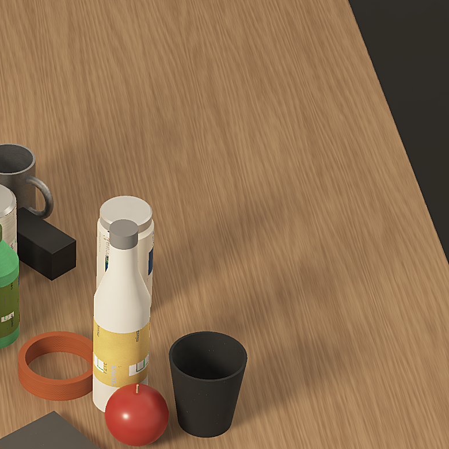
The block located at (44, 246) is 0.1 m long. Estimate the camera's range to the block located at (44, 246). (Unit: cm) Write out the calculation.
Actual size ≈ 10.0 cm (given)
Endpoints: (16, 230), (74, 267)
Size in the image = sqrt((74 - 16)^2 + (267 - 230)^2) = 69 px
Focal length ≈ 2410 px
Depth = focal length * actual size / size in the image = 2410 * 10.0 / 69 = 349.3 cm
